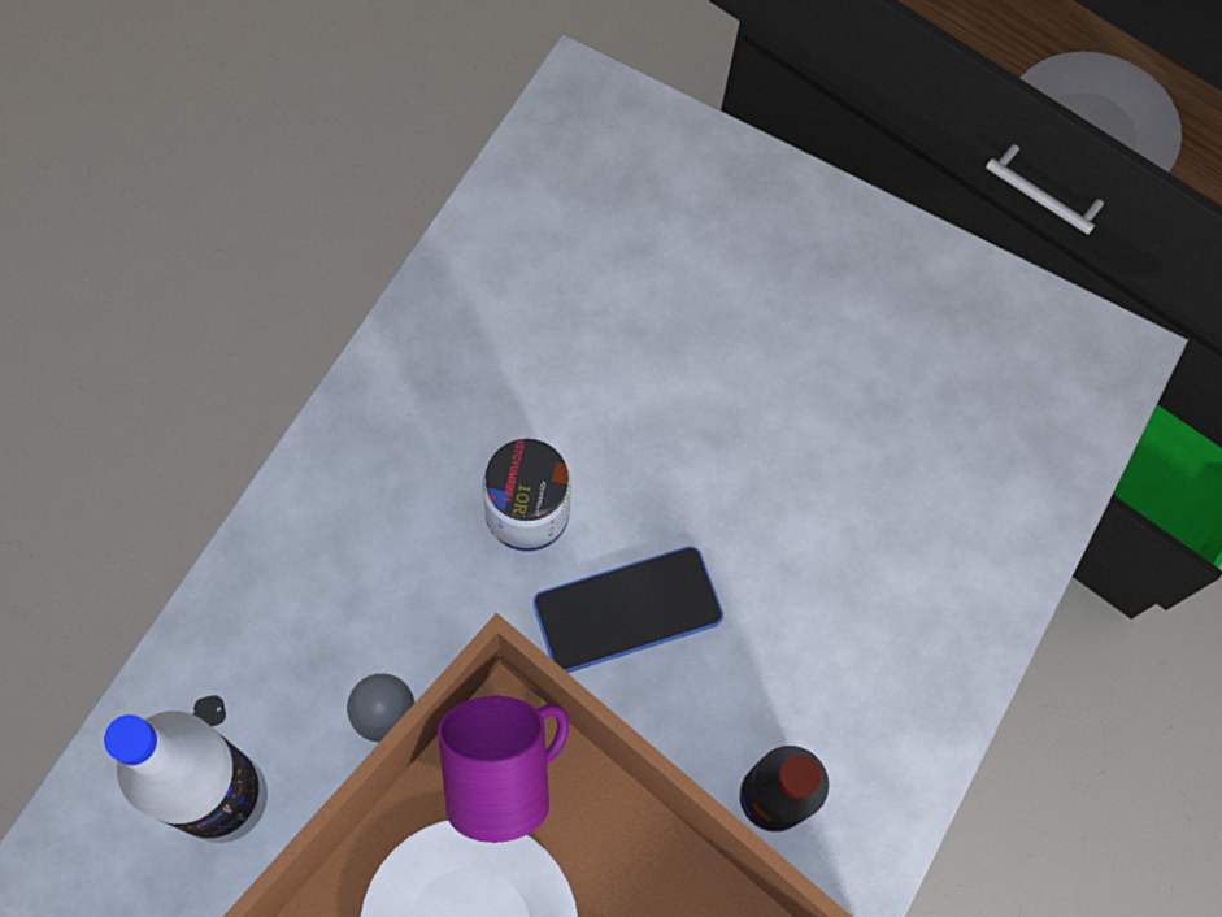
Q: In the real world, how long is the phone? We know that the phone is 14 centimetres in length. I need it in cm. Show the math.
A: Real size ~ 14.0 cm (from the question)
There's nothing to calculate: the length is 14.0 cm.
